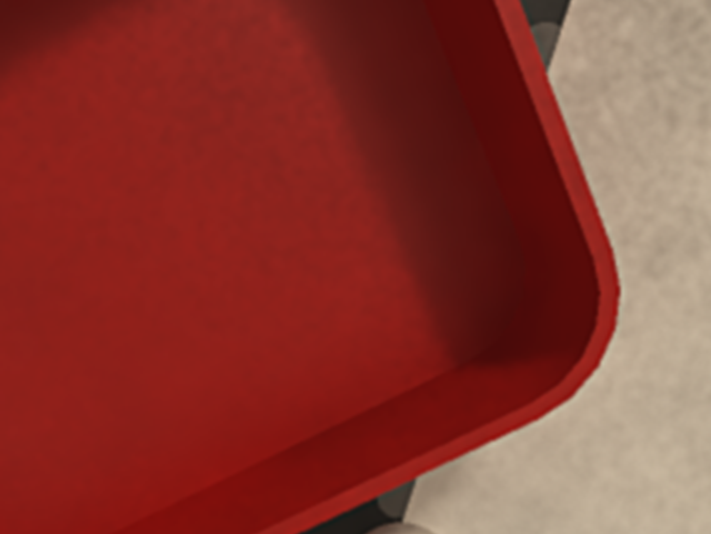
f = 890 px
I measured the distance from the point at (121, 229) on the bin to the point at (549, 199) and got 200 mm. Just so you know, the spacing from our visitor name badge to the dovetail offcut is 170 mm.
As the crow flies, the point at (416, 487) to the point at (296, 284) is 133 mm.
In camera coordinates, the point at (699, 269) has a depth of 509 mm.
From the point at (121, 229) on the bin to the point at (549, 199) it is 200 mm.
